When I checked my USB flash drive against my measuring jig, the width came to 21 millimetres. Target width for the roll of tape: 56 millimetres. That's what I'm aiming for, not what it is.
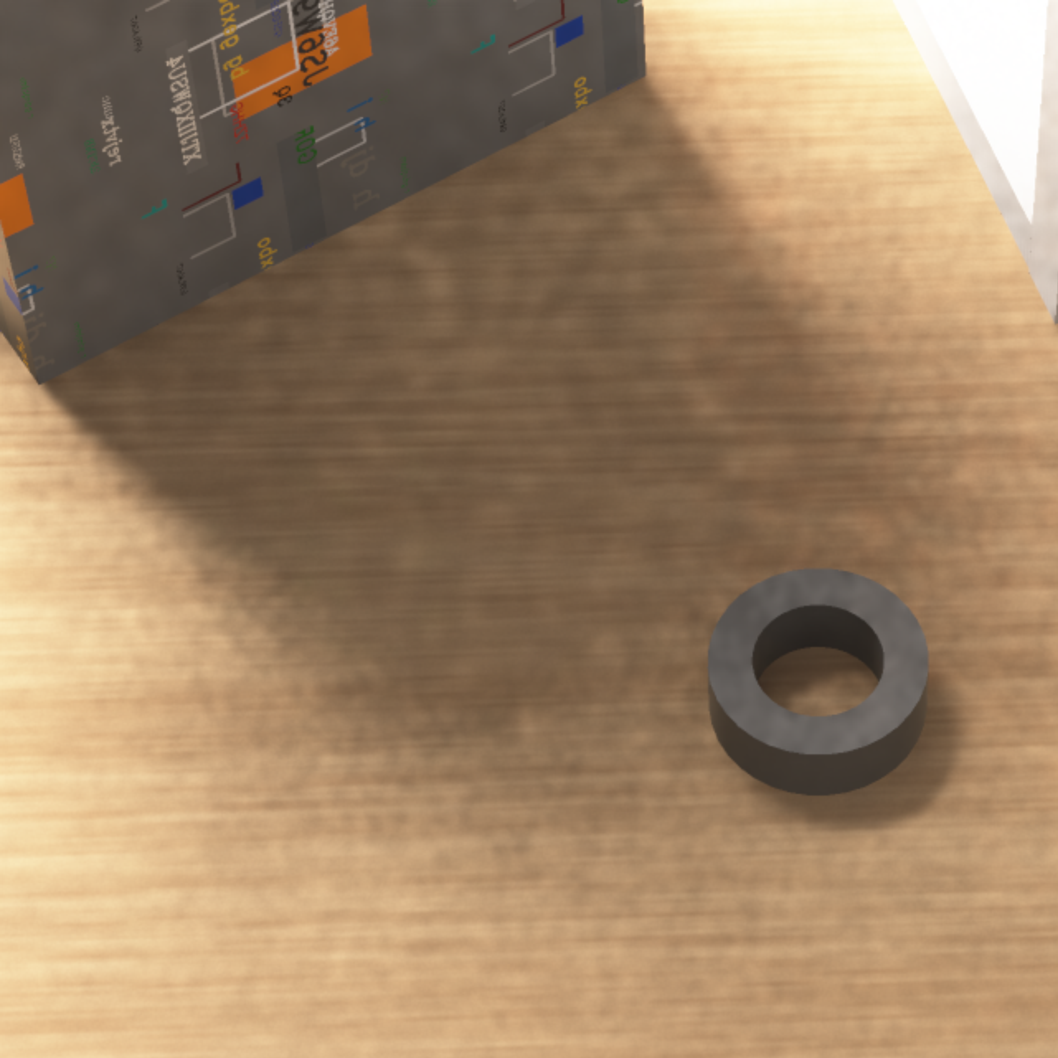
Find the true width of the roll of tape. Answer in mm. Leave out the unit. 52
